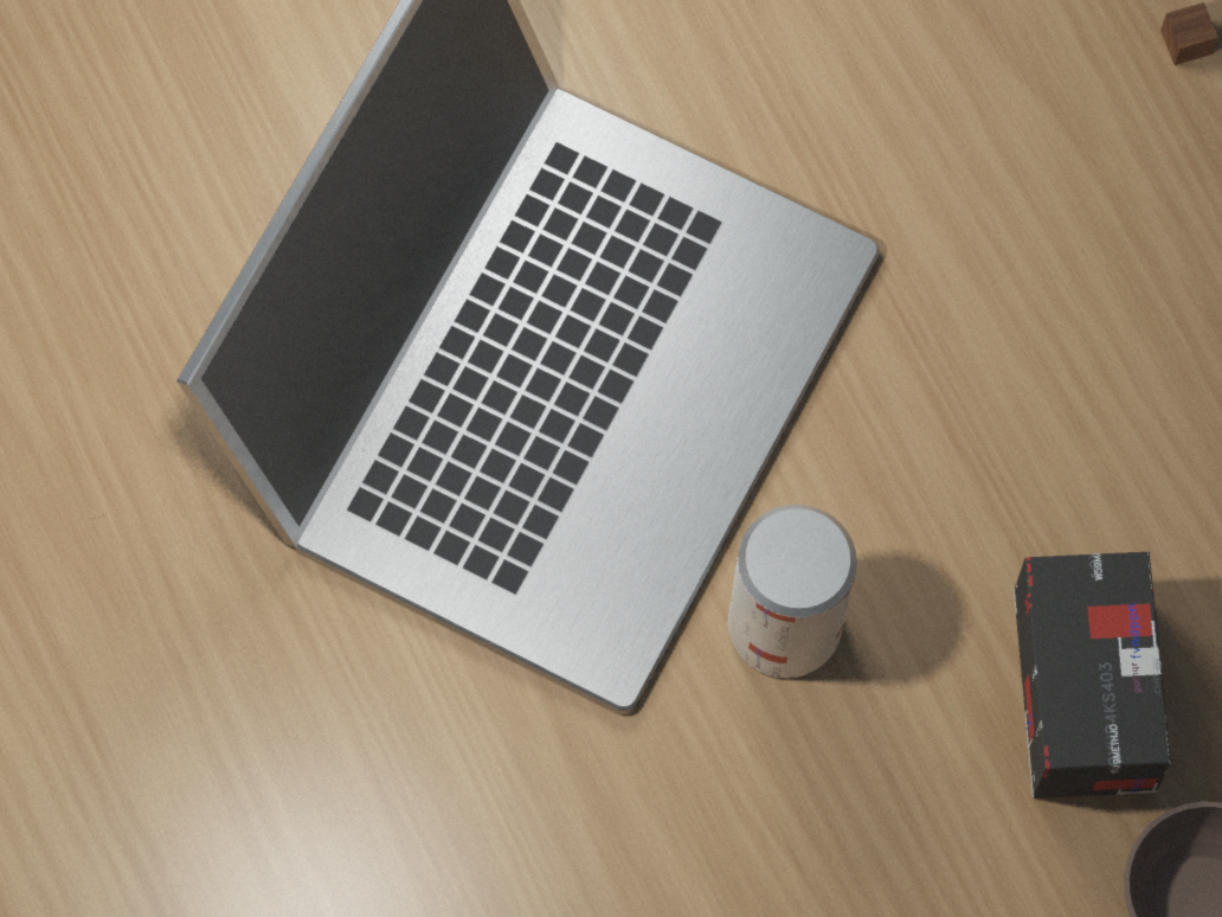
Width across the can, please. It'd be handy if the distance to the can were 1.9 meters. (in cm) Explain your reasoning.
Depth ≈ 250.9 cm
Edge pixels: (734, 577), (847, 604)
Apparent span = √((847 - 734)² + (604 - 577)²) = 116 px
Focal length ≈ 4540 px
Physical span = depth · apparent span / focal length = 250.9 · 116 / 4540 = 6.4 cm
